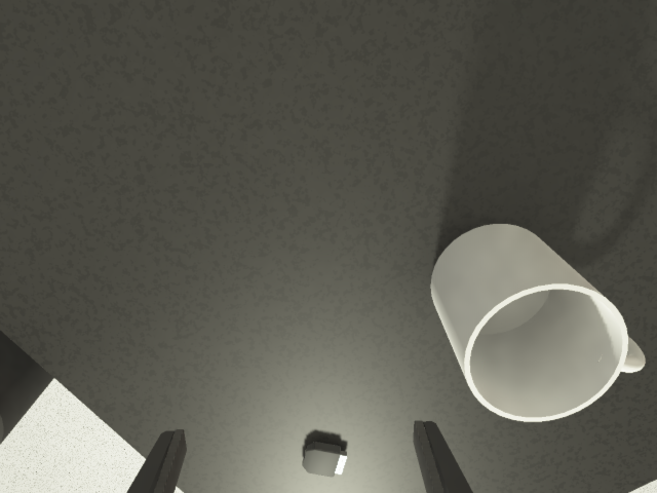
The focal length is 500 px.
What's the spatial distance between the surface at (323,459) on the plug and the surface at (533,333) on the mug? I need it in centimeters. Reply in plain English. Between the surface at (323,459) on the plug and the surface at (533,333) on the mug, the distance is 20 cm.
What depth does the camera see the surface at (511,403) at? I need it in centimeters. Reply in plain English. Seen from the camera, the surface at (511,403) lies at a depth of 30 cm.
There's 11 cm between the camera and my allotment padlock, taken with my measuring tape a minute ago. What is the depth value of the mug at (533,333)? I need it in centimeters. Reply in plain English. The distance from the camera to the mug at (533,333) is 36 cm.
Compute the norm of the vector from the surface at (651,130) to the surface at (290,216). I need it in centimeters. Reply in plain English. The segment joining the surface at (651,130) and the surface at (290,216) has a length of 24 cm.
